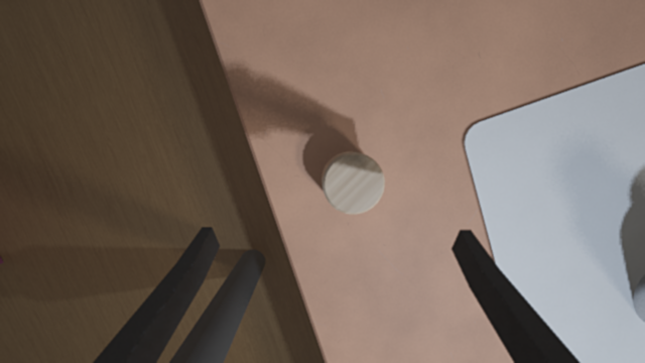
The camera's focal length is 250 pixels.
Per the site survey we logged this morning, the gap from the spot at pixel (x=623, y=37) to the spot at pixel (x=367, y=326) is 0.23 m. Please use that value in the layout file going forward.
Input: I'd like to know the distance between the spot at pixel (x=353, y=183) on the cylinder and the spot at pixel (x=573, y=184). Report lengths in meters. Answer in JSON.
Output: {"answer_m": 0.14}
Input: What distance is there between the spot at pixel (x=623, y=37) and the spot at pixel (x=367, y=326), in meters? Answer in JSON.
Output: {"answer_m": 0.23}
